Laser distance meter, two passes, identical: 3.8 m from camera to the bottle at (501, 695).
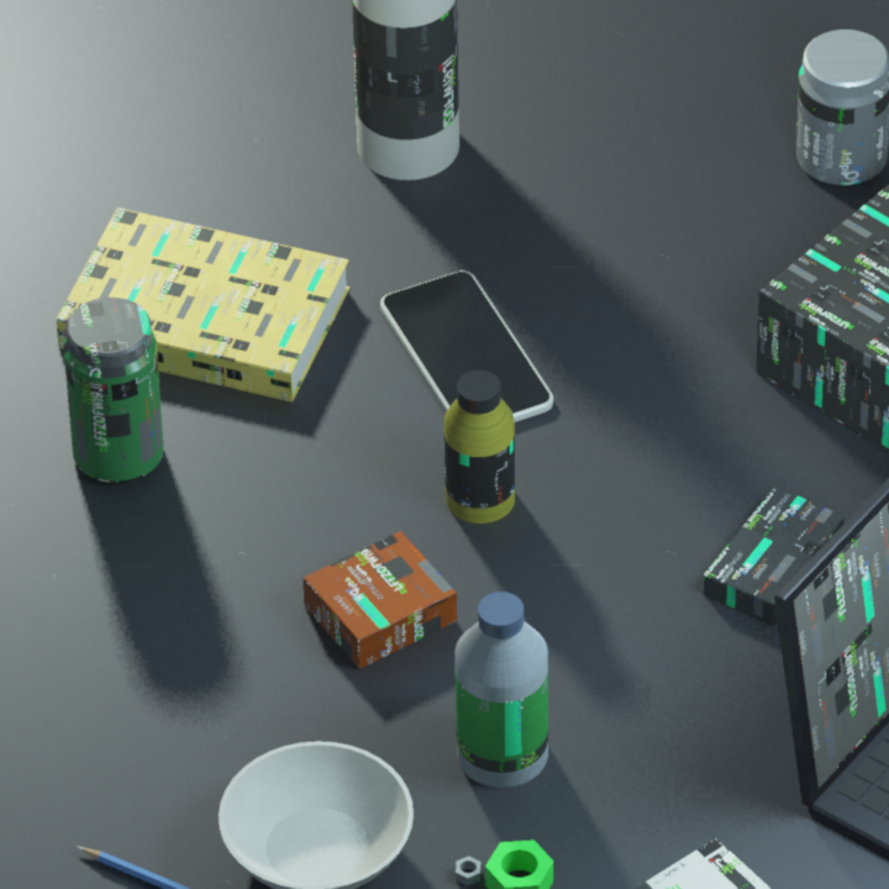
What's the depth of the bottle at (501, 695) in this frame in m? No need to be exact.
3.8 m
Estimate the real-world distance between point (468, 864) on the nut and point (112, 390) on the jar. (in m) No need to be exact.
0.4 m
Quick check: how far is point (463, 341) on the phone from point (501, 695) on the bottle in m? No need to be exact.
0.4 m
